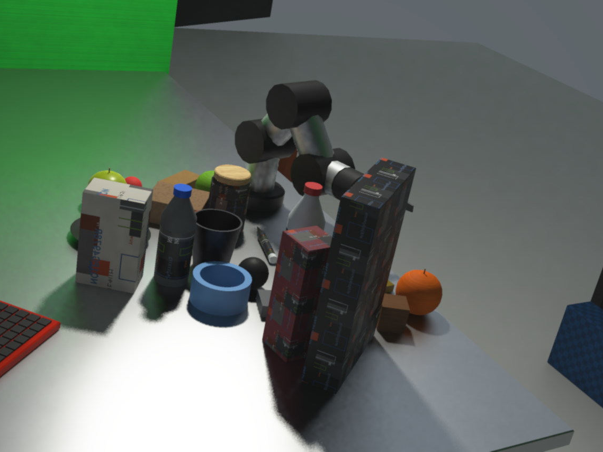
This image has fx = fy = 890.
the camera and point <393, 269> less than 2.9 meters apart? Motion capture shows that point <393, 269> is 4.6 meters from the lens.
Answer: no
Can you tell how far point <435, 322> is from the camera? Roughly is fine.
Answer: 2.1 meters
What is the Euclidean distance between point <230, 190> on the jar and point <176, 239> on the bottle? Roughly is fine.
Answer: 0.3 meters
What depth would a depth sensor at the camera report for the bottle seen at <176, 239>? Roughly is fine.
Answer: 2 meters
